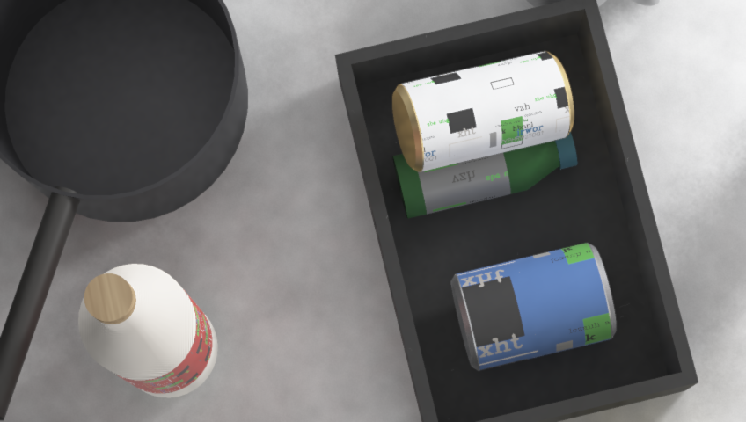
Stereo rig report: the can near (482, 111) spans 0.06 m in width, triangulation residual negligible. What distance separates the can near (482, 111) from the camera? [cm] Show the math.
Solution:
Real size = 6.0 cm, as given
Endpoints: (473, 68), (493, 153)
Size in pixels = √((493 − 473)² + (153 − 68)²) = 87 px
Focal length ≈ 1980 px
Distance = focal length × real size ÷ size in pixels = 1980 × 6.0 ÷ 87 = 136.6 cm
